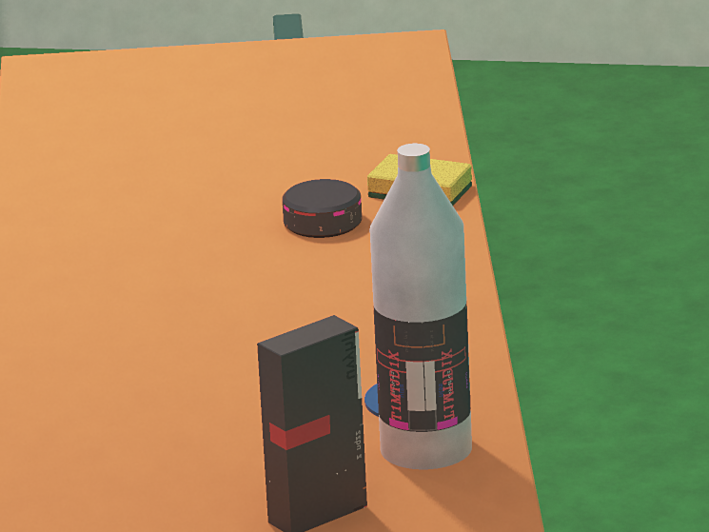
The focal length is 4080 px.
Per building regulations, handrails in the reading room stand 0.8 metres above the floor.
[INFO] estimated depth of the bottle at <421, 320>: 3.8 metres
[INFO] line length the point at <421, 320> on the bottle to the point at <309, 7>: 3.5 metres
